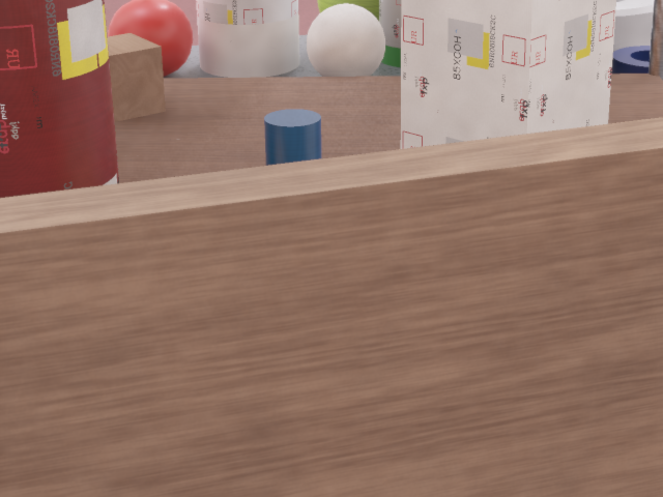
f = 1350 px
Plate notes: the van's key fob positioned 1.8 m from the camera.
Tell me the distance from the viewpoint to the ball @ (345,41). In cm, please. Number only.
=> 94
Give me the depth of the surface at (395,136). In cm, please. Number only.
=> 81.4
